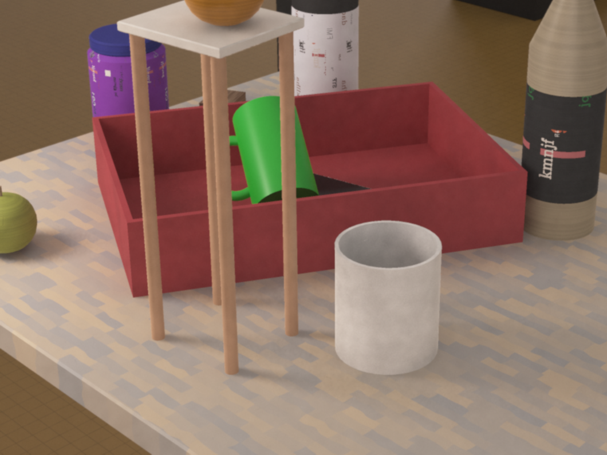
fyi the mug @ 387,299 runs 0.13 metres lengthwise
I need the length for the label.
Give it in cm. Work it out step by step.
Physical span = 13.0 cm (from the question)
So the length is 13.0 cm.
